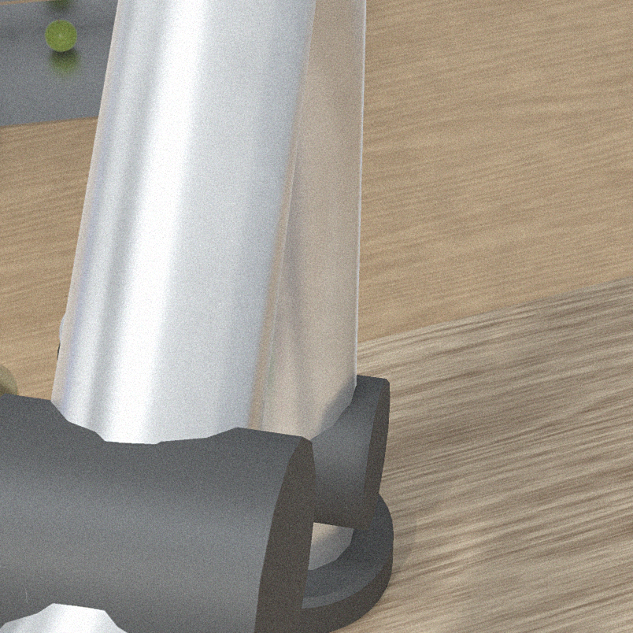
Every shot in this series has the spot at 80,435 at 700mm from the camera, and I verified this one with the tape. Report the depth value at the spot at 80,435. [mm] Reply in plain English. Based on your figure, 700 millimetres.
